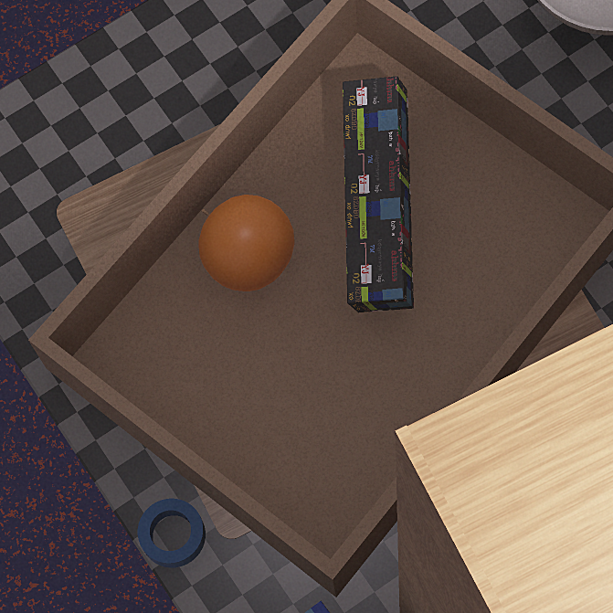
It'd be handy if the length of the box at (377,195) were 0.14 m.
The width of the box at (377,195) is 0.05 m.
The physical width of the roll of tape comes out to 0.05 m.
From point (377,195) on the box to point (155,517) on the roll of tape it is 0.31 m.
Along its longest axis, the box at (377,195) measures 0.19 m.
